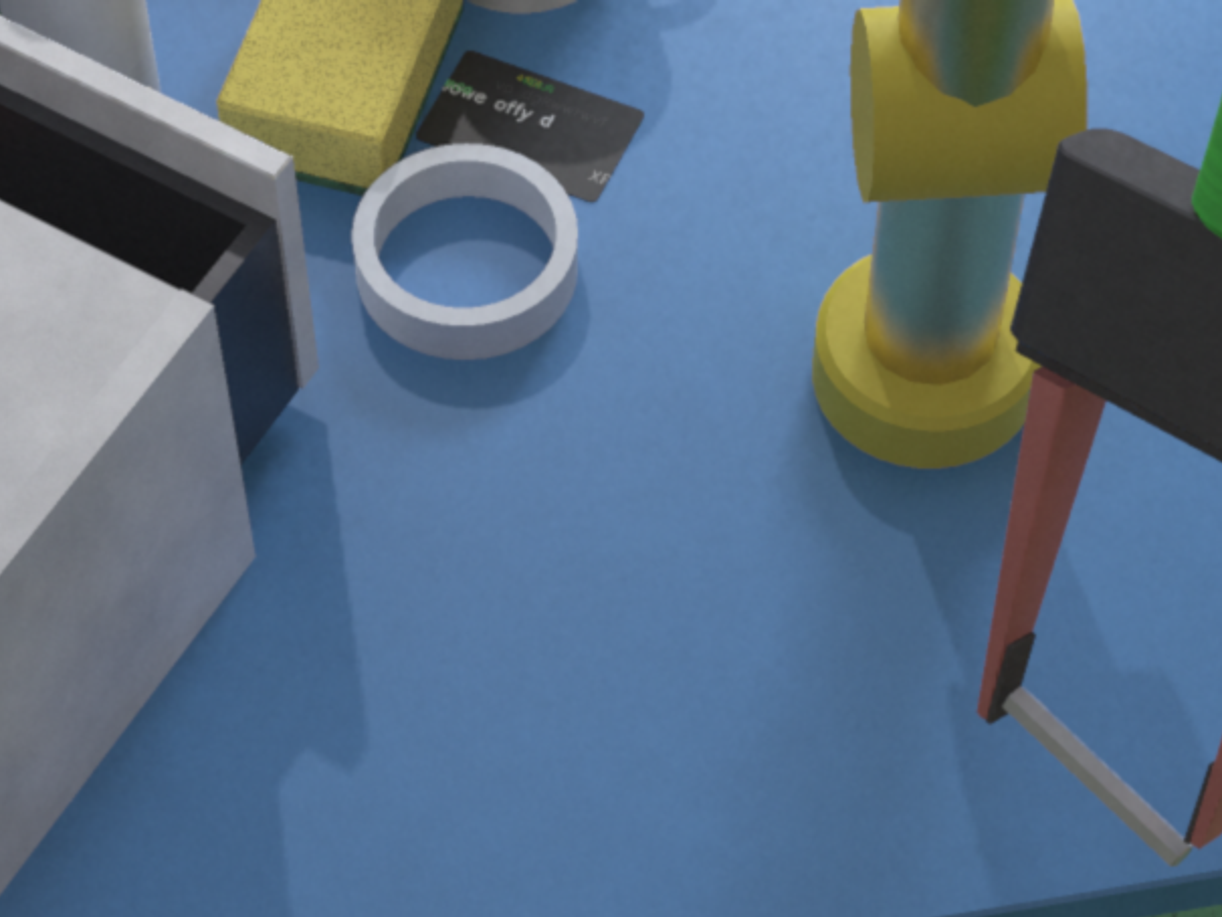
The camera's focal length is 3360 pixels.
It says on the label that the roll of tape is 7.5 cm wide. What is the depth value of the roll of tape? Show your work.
Physical size ≈ 7.5 cm (from the question)
Opposite edges: (354, 251), (576, 251)
Apparent size = 576 - 354 = 222 px
Depth = focal length · physical size / apparent size = 3360 · 7.5 / 222 = 113.5 cm
